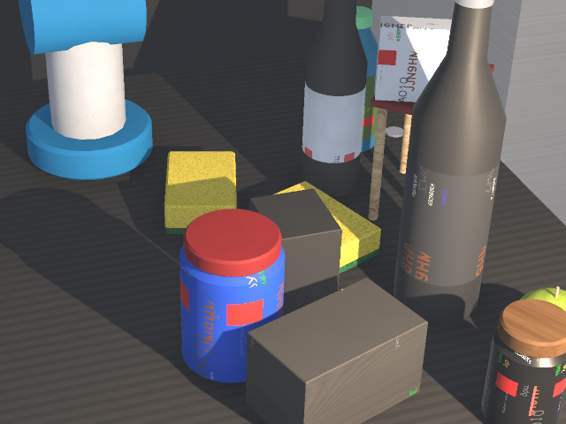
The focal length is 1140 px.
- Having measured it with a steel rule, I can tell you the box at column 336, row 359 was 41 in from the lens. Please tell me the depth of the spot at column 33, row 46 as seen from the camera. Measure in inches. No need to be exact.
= 54
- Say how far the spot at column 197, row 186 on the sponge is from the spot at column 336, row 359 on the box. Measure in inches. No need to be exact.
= 16
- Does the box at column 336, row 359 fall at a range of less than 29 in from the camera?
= no
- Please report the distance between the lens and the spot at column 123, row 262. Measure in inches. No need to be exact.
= 52
